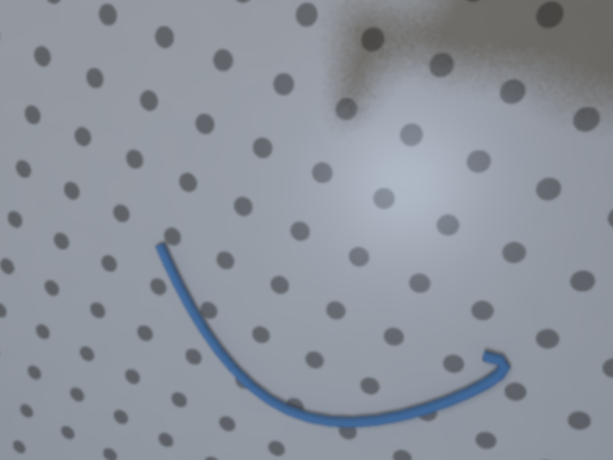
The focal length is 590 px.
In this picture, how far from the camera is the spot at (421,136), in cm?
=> 27.9
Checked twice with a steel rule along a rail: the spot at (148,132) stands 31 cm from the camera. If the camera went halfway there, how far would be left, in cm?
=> 15.5
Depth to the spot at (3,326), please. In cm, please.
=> 37.1
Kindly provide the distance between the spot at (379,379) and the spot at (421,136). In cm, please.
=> 13
